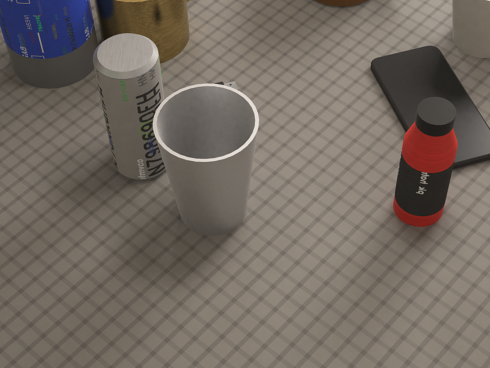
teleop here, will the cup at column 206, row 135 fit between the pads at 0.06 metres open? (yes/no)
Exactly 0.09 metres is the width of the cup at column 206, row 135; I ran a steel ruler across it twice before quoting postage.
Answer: no
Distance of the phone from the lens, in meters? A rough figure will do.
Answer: 1.08 metres
